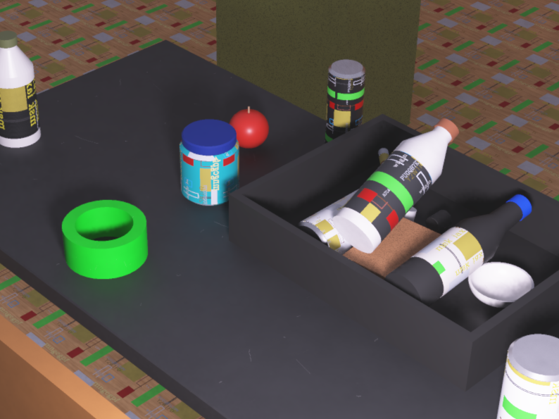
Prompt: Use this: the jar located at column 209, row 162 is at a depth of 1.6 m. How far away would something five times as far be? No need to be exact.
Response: 8 m

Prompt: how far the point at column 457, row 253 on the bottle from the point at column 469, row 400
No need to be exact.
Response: 0.2 m

